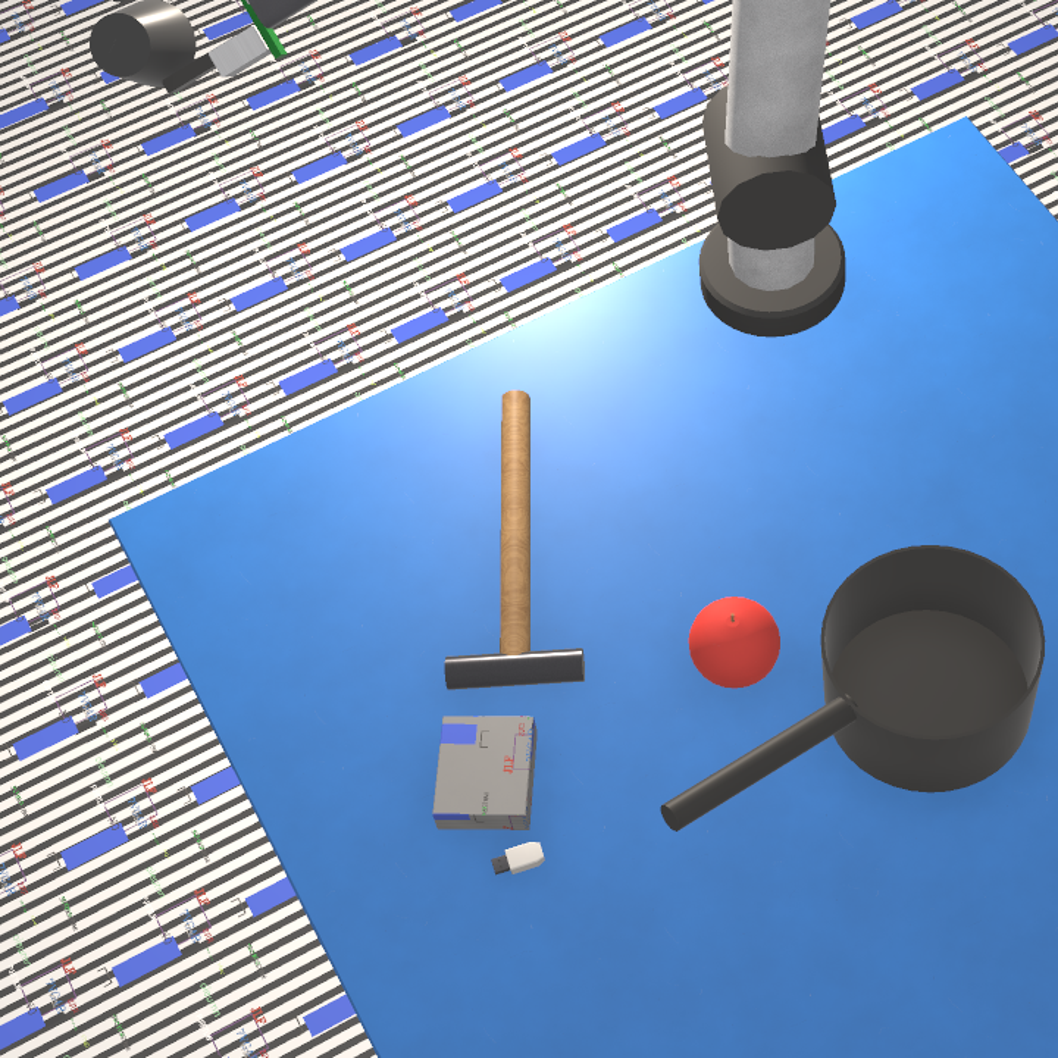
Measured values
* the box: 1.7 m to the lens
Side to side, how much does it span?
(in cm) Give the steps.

Distance = 170.0 cm (from the question)
Endpoints: (439, 769), (532, 776)
Size in the image = √((532 - 439)² + (776 - 769)²) = 93 px
Focal length ≈ 2230 px
True size = distance × size in the image / focal length = 170.0 × 93 / 2230 = 7.1 cm
